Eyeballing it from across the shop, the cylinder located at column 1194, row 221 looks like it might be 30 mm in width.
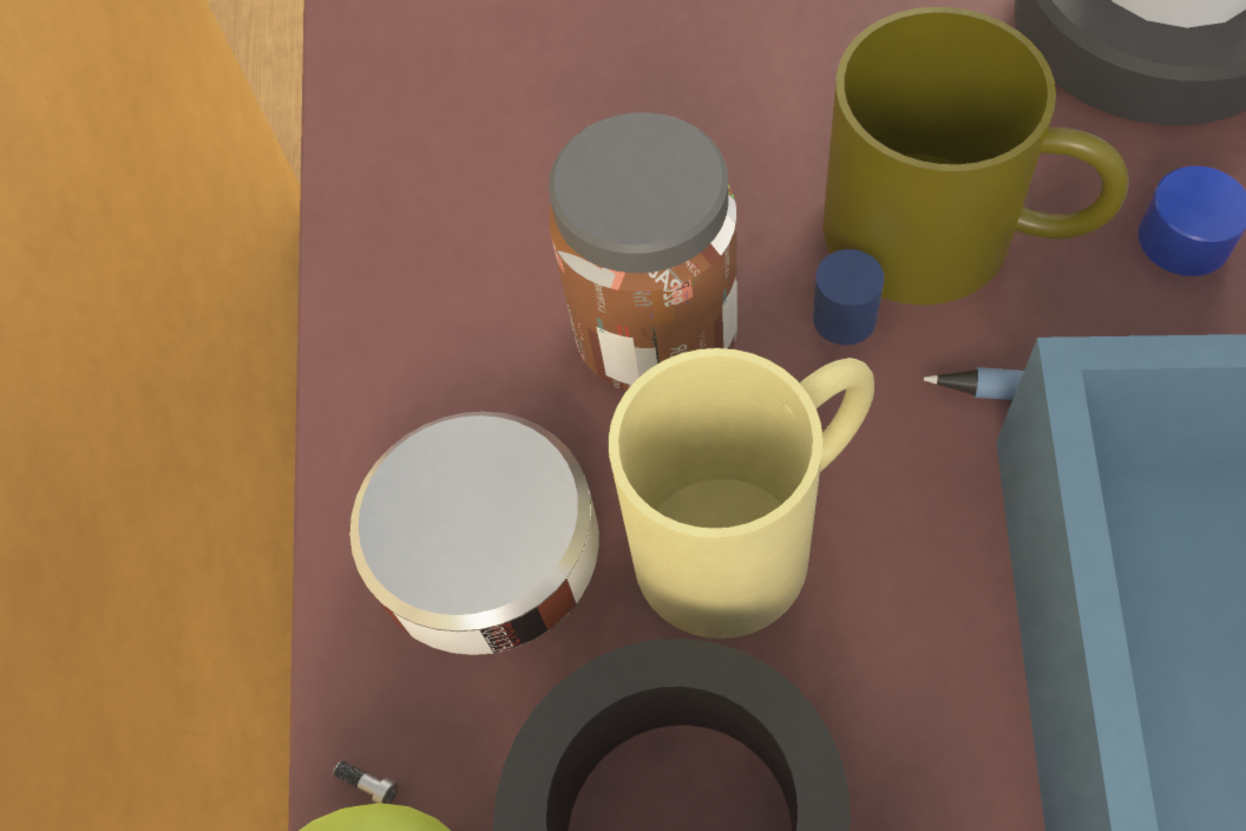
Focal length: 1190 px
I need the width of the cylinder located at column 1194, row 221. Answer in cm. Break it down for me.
Depth ≈ 48.7 cm
Edge pixels: (1153, 196), (1234, 245)
Size in pixels = √((1234 − 1153)² + (245 − 196)²) = 95 px
Actual size = depth × size in pixels ÷ focal length = 48.7 × 95 ÷ 1190 = 3.9 cm
